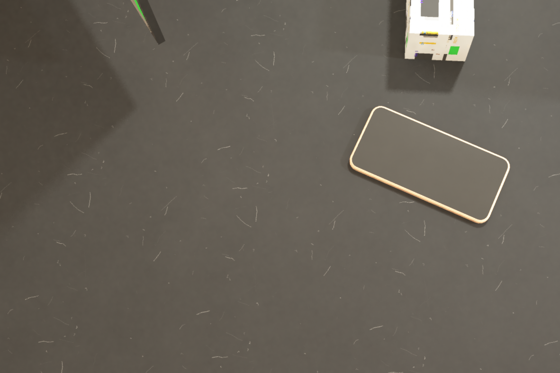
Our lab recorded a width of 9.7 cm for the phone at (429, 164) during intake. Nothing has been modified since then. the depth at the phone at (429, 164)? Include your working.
Actual size ≈ 9.7 cm, as given
Edge pixels: (415, 196), (443, 132)
Size in the image = √((443 − 415)² + (196 − 132)²) = 70 px
Focal length ≈ 890 px
Distance from the camera = focal length × actual size ÷ size in the image = 890 × 9.7 ÷ 70 = 123.3 cm
